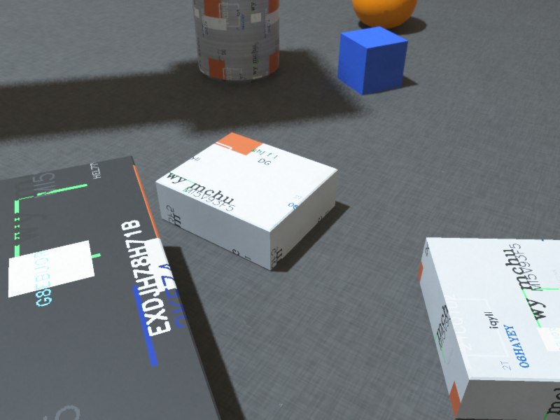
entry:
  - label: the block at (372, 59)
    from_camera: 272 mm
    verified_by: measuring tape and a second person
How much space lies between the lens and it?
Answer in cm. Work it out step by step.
Distance: about 27.2 cm (your figure)
Answer: 27.2 cm
